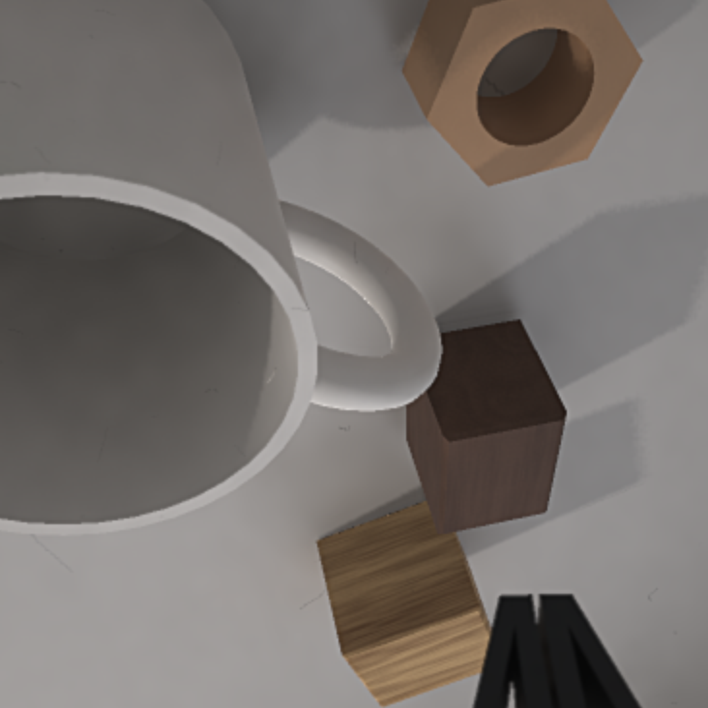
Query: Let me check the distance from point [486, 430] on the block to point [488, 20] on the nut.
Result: 9.6 cm.
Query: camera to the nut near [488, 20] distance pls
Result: 16.7 cm.
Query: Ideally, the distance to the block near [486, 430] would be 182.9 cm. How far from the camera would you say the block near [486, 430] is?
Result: 22 cm.
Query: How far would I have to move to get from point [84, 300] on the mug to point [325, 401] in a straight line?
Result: 6.7 cm.
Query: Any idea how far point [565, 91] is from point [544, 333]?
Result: 8.3 cm.
